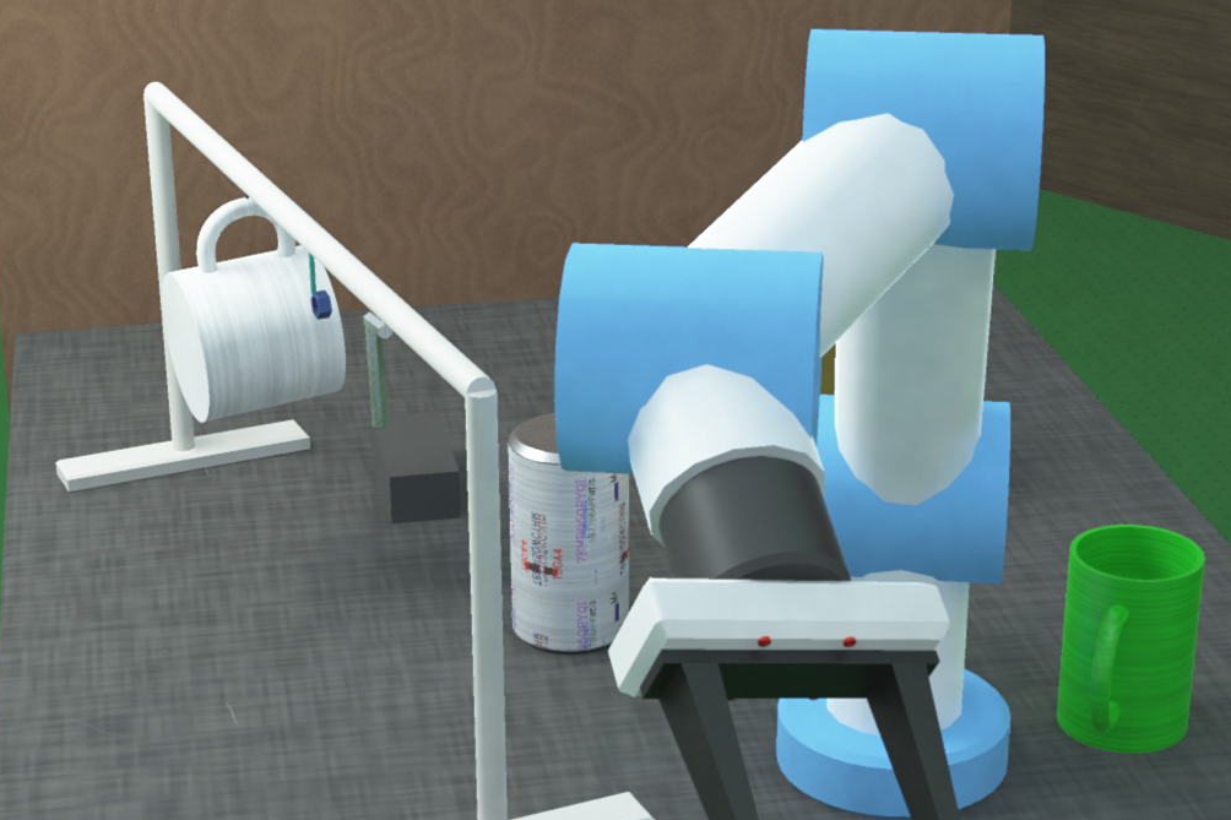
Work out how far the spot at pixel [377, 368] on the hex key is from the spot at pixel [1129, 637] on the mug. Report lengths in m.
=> 0.4 m.
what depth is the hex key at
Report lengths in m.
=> 1.32 m.
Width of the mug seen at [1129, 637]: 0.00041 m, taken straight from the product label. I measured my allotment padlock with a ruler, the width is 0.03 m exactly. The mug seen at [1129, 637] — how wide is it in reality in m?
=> 0.00041 m can't be right. It looks like about 0.07 m.
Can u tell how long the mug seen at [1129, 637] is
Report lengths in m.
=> 0.12 m.
